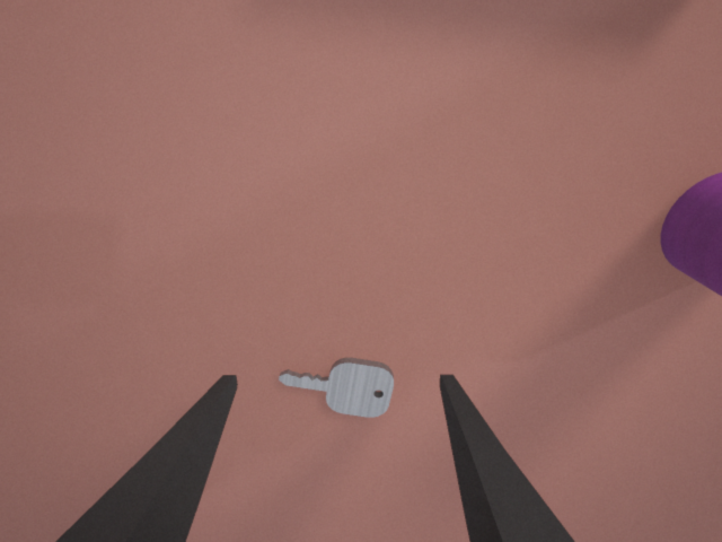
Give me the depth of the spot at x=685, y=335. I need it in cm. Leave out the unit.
15.1
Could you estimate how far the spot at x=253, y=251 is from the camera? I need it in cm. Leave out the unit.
14.4
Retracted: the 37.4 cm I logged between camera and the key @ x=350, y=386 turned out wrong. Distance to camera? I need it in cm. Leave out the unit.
16.2
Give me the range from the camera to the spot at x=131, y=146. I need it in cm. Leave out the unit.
13
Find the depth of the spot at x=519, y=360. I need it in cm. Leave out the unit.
15.8
